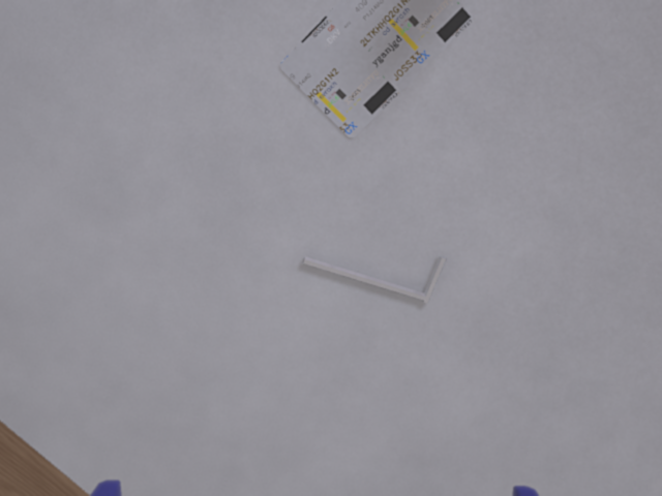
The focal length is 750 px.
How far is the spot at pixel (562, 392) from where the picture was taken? 45 cm
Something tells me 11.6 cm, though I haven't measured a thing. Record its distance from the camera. 45 cm
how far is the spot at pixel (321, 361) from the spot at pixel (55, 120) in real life 19.7 cm
